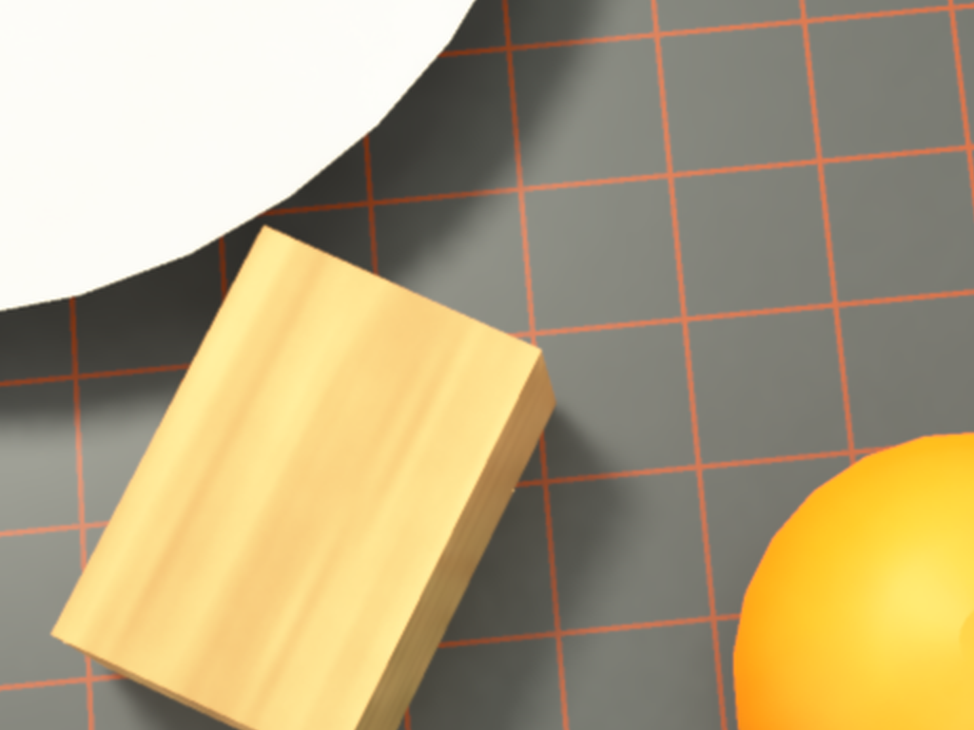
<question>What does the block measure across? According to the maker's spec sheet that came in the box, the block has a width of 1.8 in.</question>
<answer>1.8 in</answer>
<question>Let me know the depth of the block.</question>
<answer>approximately 12.8 in</answer>
